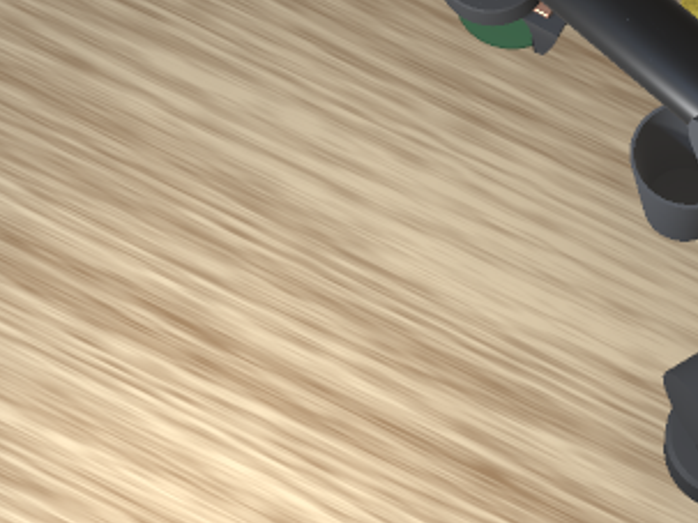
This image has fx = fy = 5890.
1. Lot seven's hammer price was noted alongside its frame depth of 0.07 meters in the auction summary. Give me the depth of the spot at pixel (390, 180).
4.4 meters
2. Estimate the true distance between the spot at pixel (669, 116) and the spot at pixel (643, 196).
0.06 meters
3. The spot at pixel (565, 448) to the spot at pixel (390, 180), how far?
0.25 meters
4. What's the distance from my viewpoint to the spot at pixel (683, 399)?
4.19 meters
